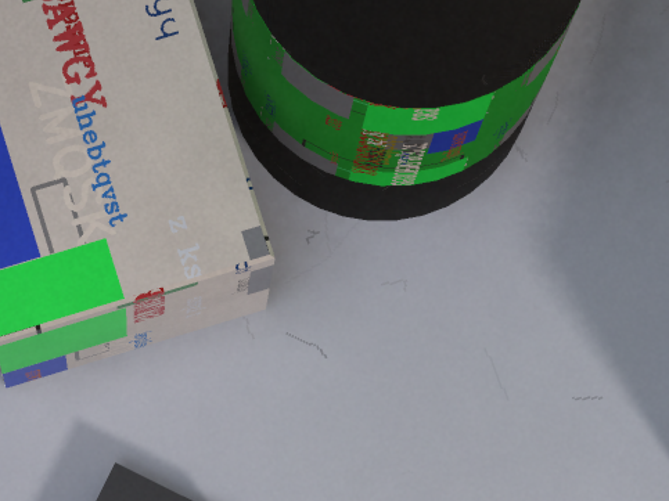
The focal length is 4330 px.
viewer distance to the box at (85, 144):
0.78 m
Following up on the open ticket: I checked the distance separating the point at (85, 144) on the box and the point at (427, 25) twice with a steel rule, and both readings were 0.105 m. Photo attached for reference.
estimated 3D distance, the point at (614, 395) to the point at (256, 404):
0.069 m
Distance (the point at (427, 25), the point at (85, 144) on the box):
0.105 m
